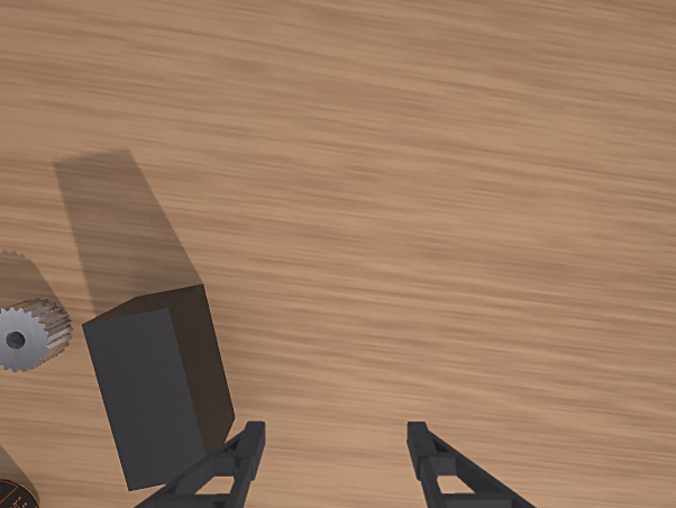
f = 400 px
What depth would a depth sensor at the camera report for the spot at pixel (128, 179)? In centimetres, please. 25.8 cm
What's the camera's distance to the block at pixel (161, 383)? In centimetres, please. 21.6 cm
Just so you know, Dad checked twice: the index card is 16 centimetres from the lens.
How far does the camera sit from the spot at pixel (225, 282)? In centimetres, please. 26.8 cm
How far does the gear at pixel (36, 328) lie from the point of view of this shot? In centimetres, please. 24.7 cm
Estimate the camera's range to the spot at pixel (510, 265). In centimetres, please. 27 cm
